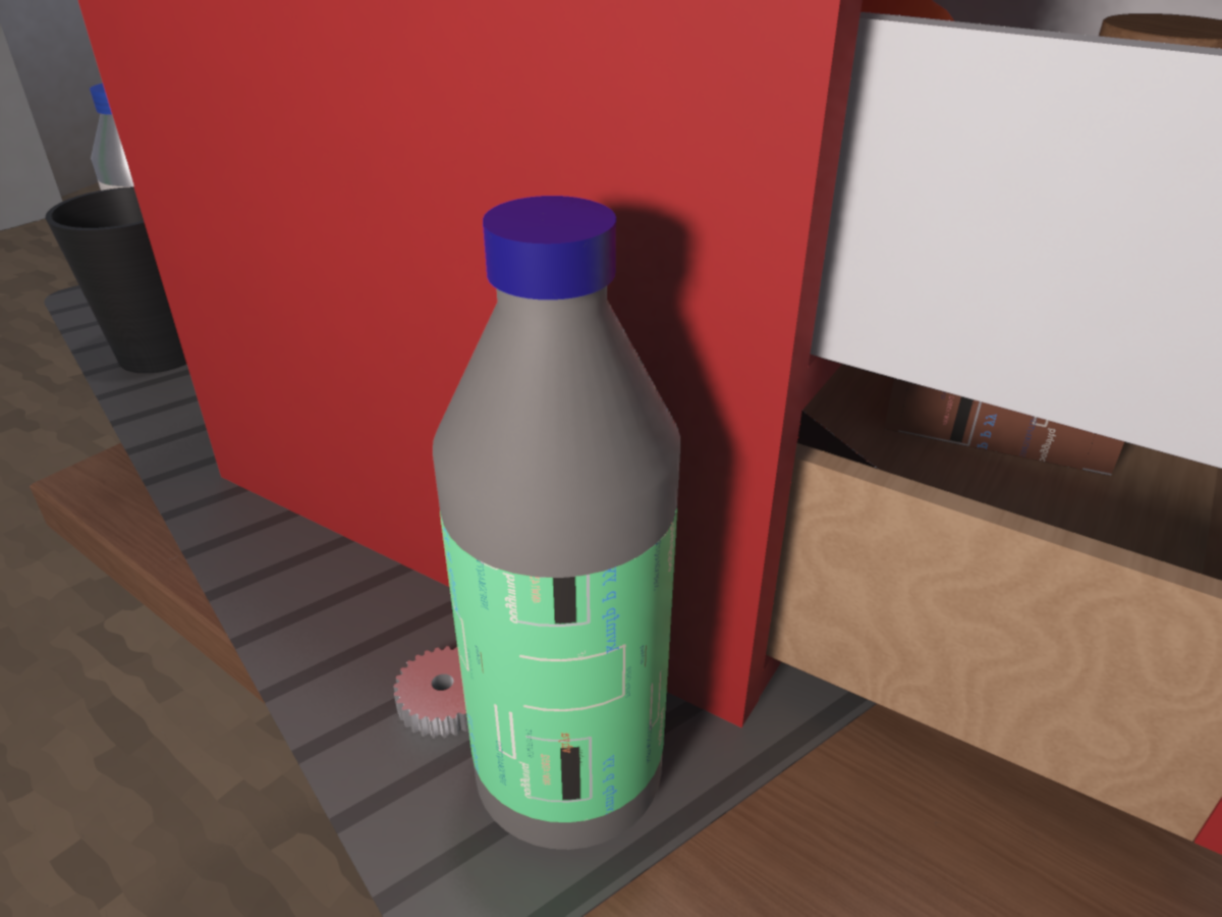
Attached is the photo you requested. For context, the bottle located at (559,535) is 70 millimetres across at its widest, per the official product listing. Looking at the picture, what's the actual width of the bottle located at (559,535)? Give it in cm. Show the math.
Real size ~ 7.0 cm, as given
There's nothing to calculate: the width is 7.0 cm.
